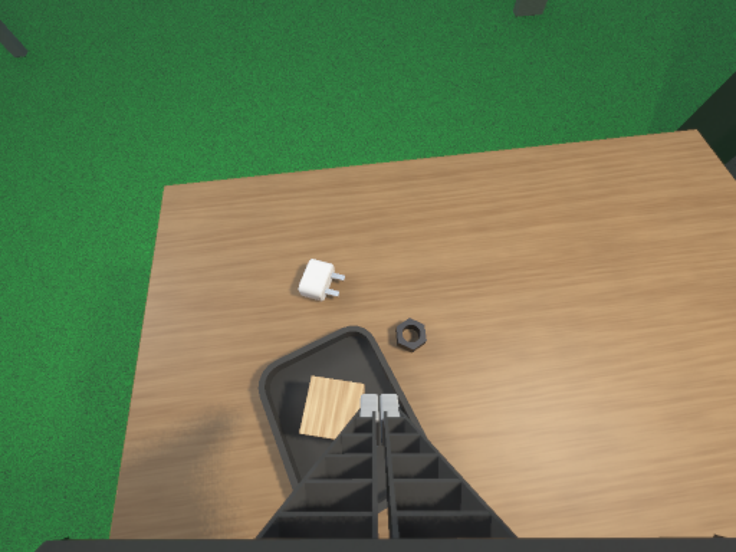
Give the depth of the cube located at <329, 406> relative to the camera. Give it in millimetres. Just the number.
318

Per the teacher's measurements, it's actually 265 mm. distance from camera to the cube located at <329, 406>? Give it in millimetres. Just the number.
265

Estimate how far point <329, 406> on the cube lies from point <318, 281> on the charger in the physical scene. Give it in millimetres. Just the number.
121

